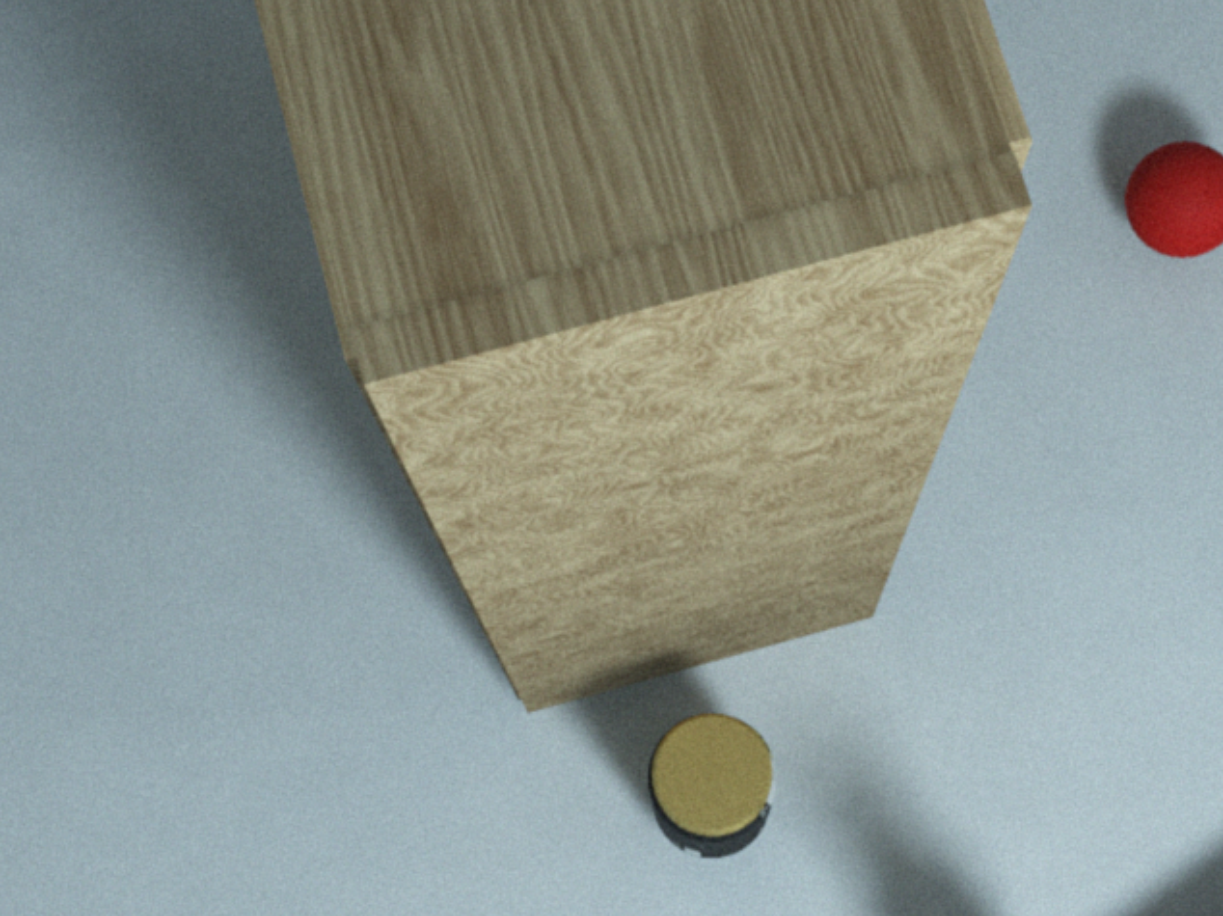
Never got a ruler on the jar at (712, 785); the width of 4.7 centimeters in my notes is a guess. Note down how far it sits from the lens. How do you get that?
Real span ≈ 6.3 cm
Endpoints: (649, 785), (774, 785)
Apparent span = 774 - 649 = 125 px
Focal length ≈ 2350 px
Distance from the camera = focal length * real span / apparent span = 2350 * 6.3 / 125 = 118.4 cm
